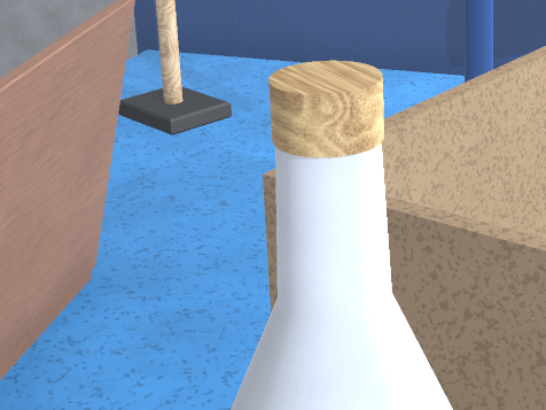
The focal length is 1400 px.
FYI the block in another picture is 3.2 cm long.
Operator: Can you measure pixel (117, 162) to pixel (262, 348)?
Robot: The distance is about 81.3 cm.
